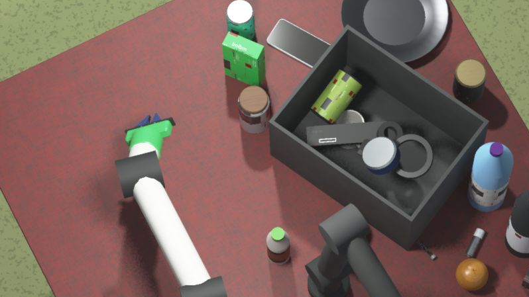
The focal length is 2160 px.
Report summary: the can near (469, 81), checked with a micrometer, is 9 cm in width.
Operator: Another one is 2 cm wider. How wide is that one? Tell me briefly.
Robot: It works out to 11 cm.
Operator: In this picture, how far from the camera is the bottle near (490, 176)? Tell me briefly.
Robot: Measured from the camera, the bottle near (490, 176) is 610 cm away.
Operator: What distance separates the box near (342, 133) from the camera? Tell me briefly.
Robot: Seen from the camera, the box near (342, 133) lies at a depth of 631 cm.
